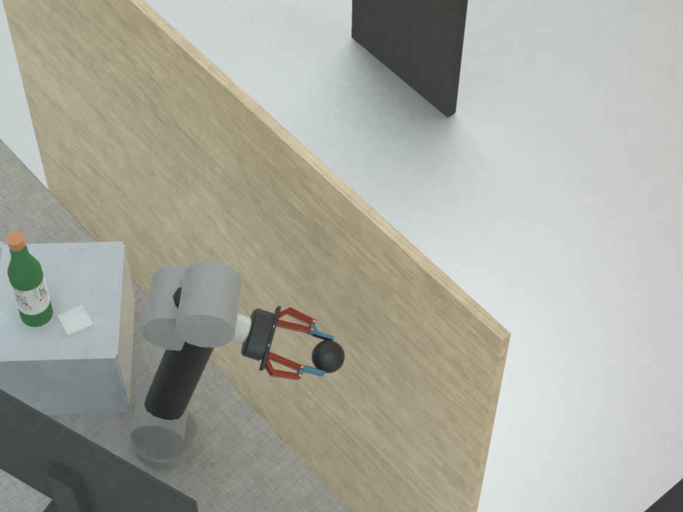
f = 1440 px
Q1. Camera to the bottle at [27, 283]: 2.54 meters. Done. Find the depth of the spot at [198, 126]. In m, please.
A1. 2.76 meters

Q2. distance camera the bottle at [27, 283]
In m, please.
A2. 2.54 meters

